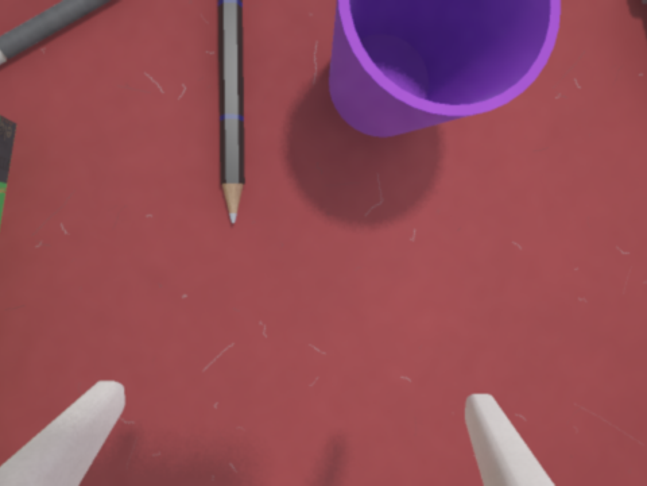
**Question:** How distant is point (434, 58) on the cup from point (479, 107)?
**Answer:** 3.4 inches

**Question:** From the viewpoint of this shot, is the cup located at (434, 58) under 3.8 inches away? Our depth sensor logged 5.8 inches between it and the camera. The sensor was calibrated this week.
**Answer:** No

